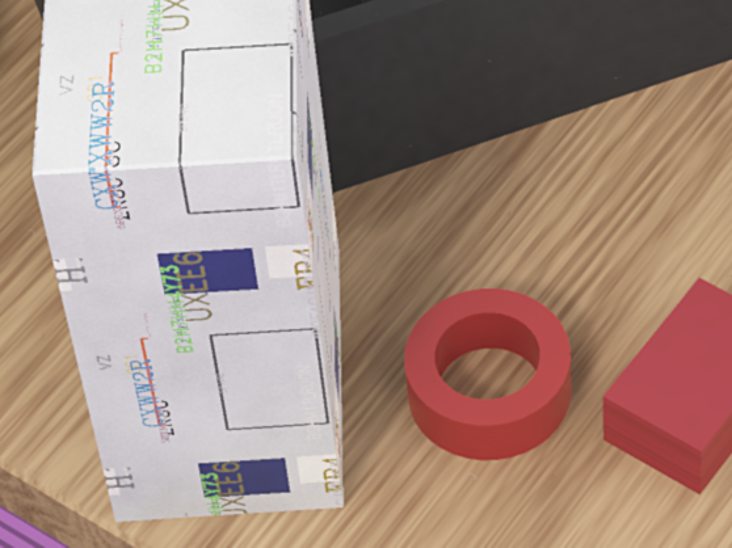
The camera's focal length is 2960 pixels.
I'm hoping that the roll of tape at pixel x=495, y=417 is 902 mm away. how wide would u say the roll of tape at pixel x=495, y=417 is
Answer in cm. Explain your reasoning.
Distance from the camera ≈ 89.2 cm
Opposite edges: (406, 376), (570, 372)
Size in the image = √((570 - 406)² + (376 - 372)²) = 164 px
Real size = distance from the camera × size in the image / focal length = 89.2 × 164 / 2960 = 4.9 cm
